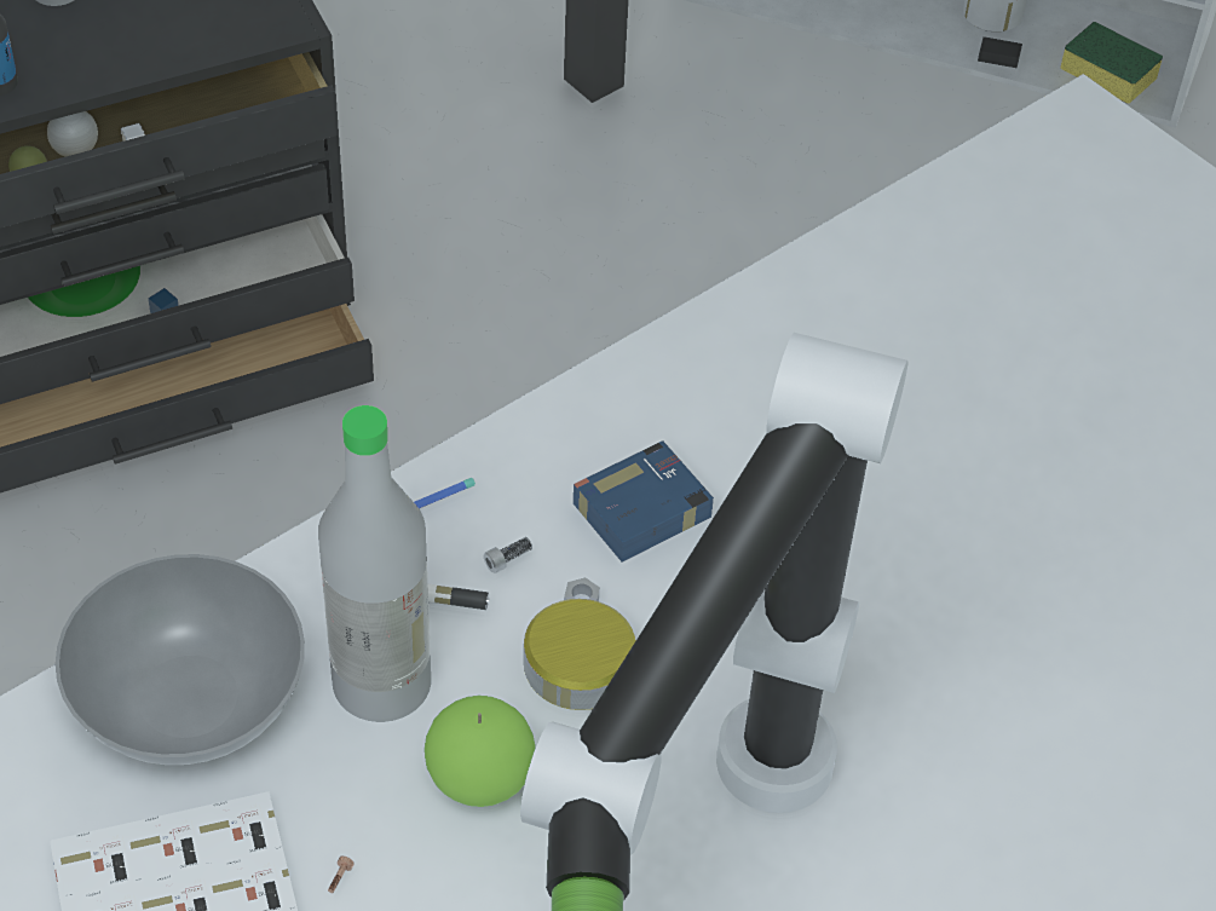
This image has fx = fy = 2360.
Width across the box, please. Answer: I'd say 0.09 meters.
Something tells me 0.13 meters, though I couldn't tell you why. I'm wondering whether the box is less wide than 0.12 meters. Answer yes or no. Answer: yes
